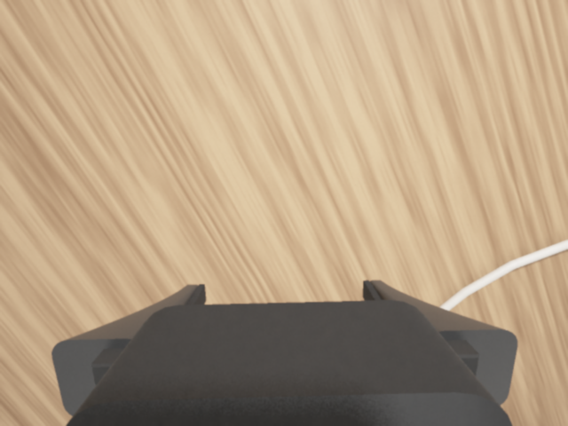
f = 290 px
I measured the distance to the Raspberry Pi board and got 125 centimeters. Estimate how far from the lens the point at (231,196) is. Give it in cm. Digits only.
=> 18.3
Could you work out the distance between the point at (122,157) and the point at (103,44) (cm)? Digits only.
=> 6.1
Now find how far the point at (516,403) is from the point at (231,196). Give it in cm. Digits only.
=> 27.6
